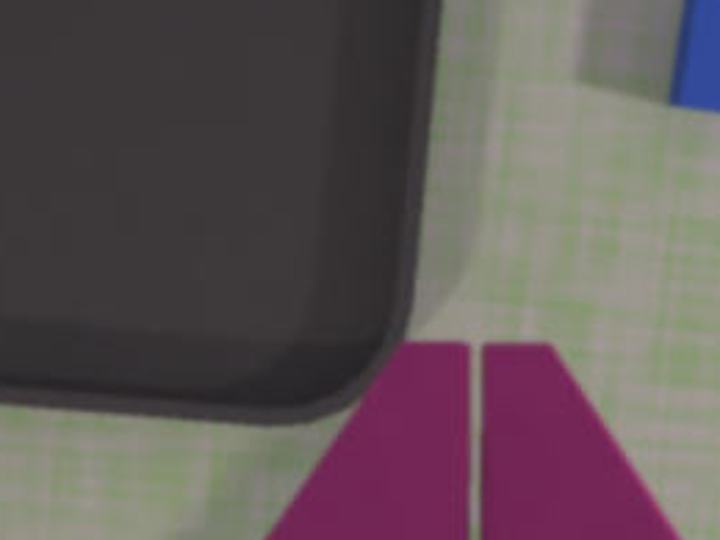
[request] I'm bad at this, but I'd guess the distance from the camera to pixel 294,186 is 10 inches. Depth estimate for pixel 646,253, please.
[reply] I'd estimate 12 inches.
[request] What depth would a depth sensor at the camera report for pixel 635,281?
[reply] Roughly 12.1 inches from the viewpoint.
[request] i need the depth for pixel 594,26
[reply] Around 11.8 inches.
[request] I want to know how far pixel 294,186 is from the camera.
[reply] Approximately 12 inches.
